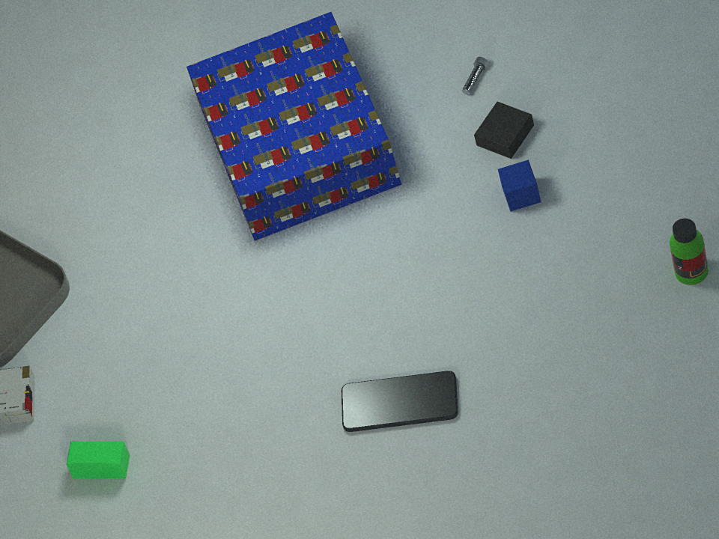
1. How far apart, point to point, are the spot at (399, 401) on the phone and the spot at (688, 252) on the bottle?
1.4 feet
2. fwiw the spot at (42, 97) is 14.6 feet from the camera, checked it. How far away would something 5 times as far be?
73 feet
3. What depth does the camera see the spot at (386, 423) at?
13.3 feet
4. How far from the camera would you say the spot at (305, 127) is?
13.9 feet
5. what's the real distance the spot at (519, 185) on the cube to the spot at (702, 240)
0.8 feet
